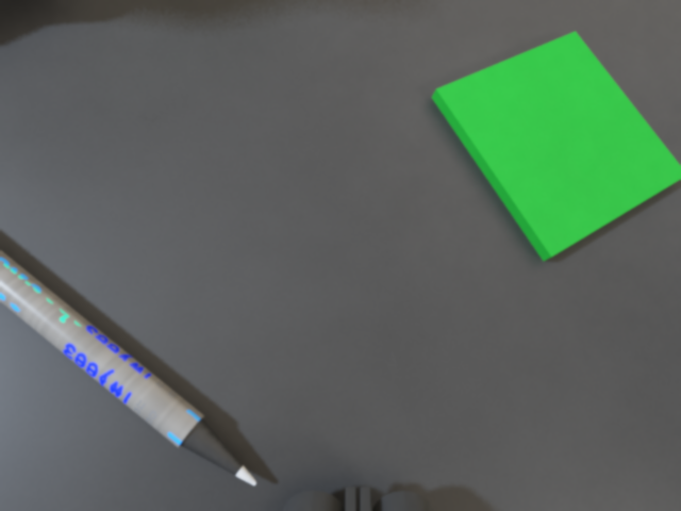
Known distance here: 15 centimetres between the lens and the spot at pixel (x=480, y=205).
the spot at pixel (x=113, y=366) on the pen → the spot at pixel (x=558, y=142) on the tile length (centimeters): 14.5
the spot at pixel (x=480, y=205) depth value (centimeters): 15
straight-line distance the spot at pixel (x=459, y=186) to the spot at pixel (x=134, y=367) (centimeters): 10.4
